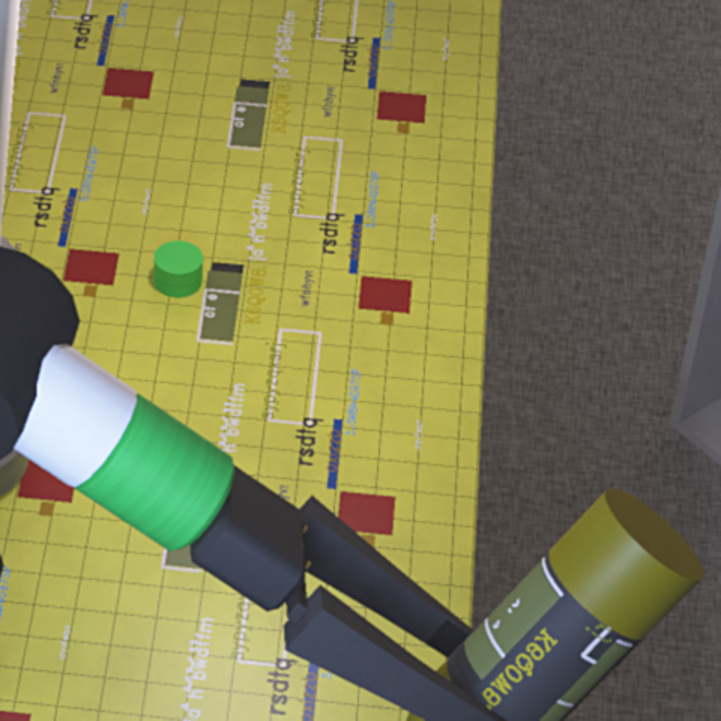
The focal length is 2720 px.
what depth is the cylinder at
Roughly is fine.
184 centimetres

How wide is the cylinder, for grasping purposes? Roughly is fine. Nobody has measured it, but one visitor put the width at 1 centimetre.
3 centimetres

